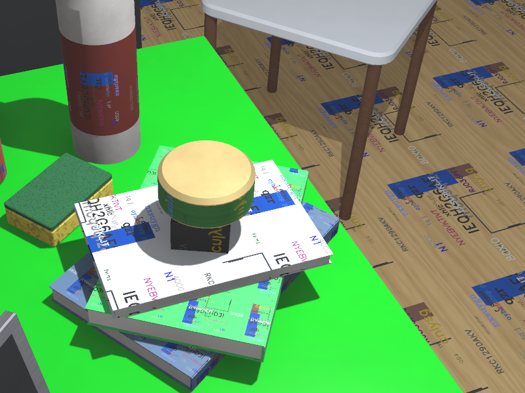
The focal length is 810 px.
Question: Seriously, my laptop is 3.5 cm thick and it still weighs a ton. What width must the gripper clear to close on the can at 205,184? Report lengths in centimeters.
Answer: I'd say 8.2cm.

